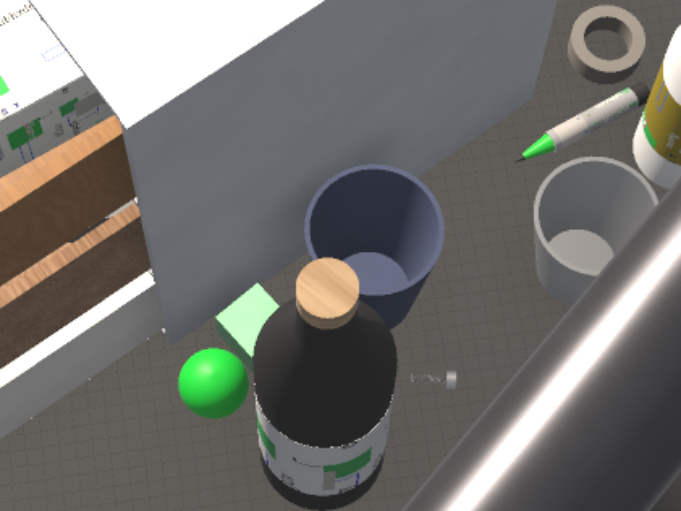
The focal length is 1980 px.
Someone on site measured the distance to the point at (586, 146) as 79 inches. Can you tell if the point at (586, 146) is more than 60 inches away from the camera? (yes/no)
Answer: yes
